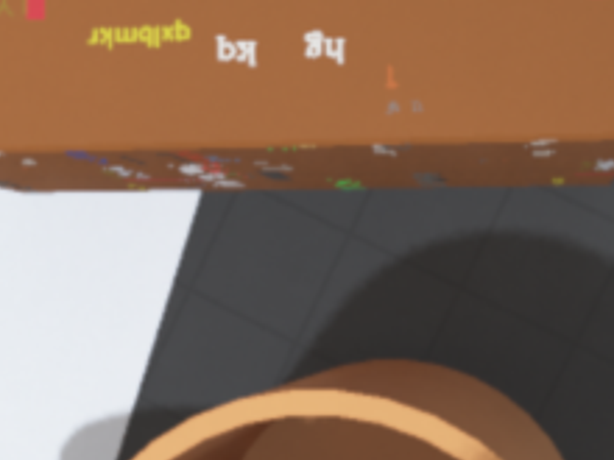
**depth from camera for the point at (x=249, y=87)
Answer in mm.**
around 191 mm

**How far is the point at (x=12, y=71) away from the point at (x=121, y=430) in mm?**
around 95 mm

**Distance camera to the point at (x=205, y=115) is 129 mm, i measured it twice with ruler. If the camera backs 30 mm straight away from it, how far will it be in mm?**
159 mm

